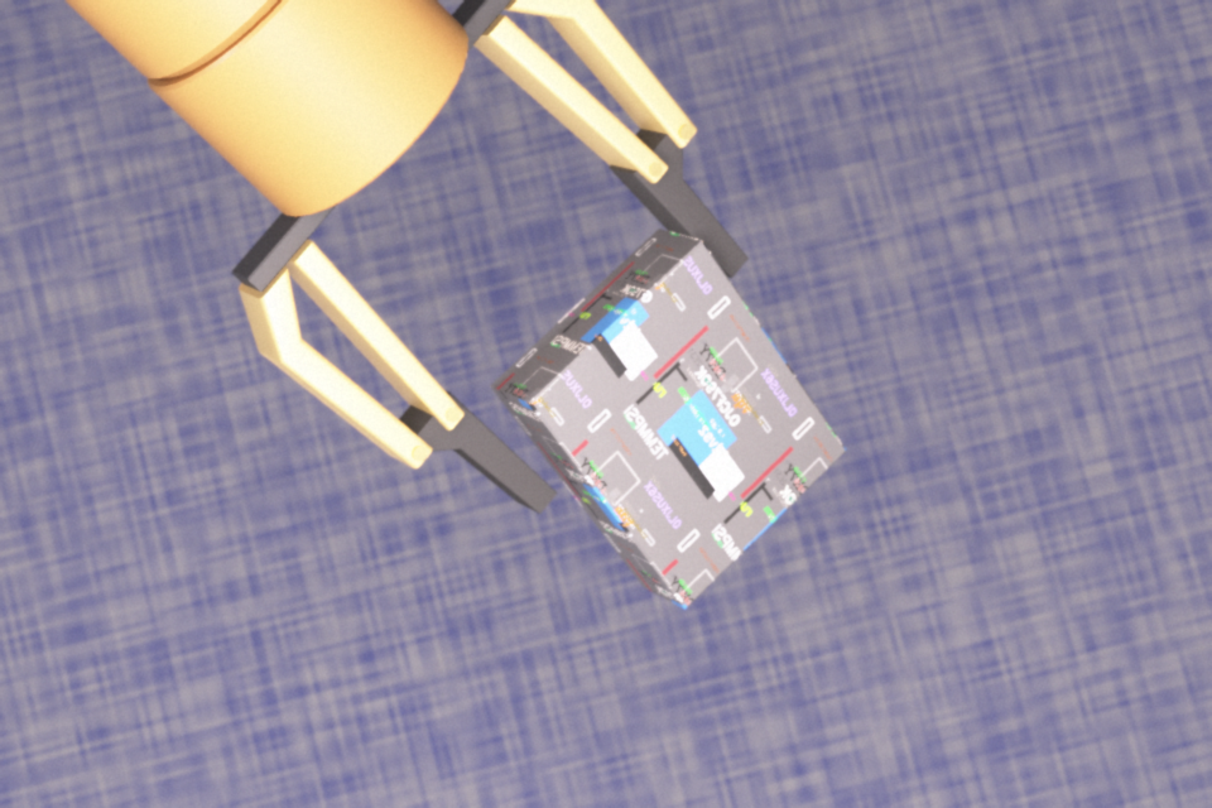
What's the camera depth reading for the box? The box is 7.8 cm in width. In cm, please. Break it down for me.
Real span ≈ 7.8 cm, as given
Edges: (573, 494), (772, 342)
Span in the image = √((772 - 573)² + (494 - 342)²) = 250 px
Focal length ≈ 2500 px
Depth = focal length · real span / span in the image = 2500 · 7.8 / 250 = 78.0 cm
